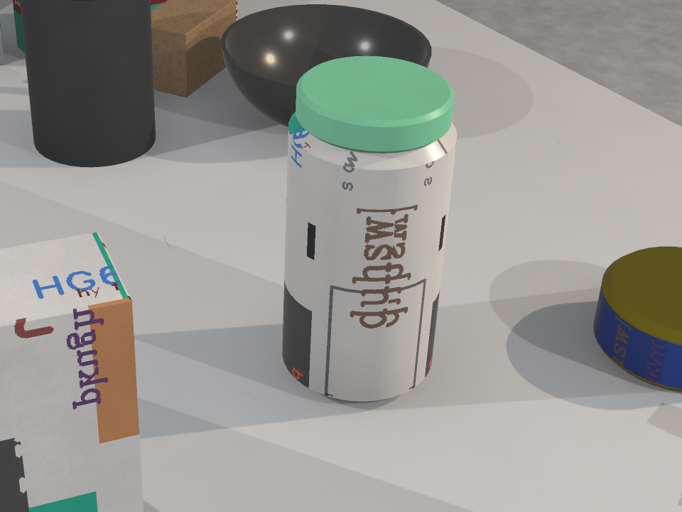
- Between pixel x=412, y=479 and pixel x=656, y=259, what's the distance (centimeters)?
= 18.6
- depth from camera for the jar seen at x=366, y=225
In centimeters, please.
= 51.1
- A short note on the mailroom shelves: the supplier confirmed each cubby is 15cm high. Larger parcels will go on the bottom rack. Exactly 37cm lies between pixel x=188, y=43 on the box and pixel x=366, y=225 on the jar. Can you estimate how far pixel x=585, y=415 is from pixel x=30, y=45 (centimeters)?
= 41.1
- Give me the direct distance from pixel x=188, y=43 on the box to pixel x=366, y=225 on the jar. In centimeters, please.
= 37
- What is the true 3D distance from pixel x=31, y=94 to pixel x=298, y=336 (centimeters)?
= 29.9
